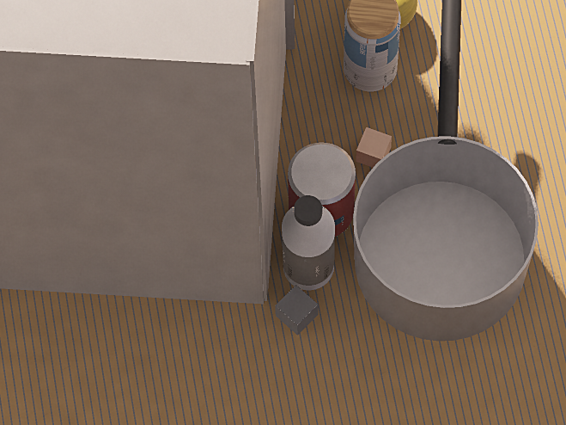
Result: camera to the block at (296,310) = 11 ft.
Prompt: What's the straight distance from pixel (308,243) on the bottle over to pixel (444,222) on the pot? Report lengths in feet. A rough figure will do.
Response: 1

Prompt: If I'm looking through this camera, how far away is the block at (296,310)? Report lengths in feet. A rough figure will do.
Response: 11

